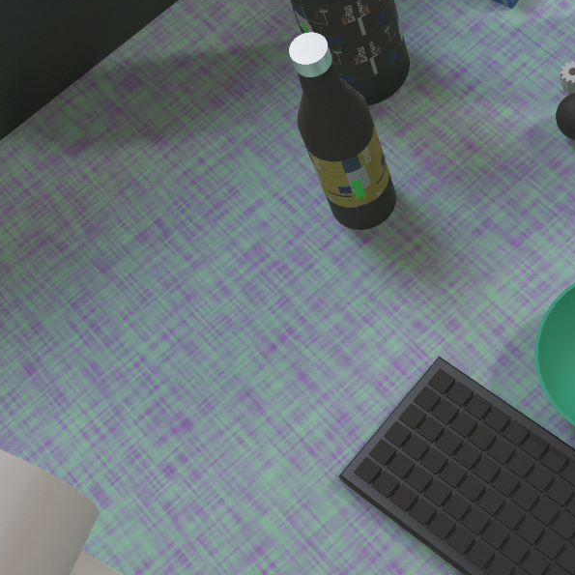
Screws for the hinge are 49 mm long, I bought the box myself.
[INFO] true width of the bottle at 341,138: 57 mm
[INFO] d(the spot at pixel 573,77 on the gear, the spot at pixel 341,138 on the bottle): 253 mm
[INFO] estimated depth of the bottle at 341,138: 1182 mm
